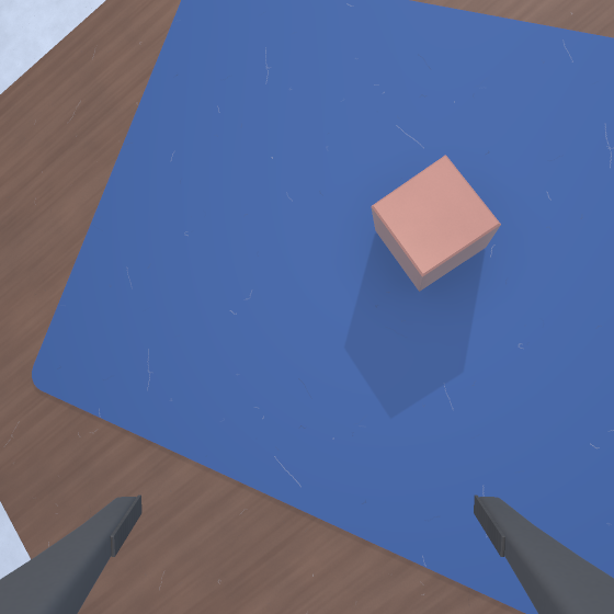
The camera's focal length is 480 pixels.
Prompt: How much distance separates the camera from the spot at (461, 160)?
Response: 30.1 centimetres.

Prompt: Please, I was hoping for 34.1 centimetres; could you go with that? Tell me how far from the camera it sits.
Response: 30.1 centimetres.

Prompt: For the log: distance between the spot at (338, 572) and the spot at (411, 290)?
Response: 17.5 centimetres.

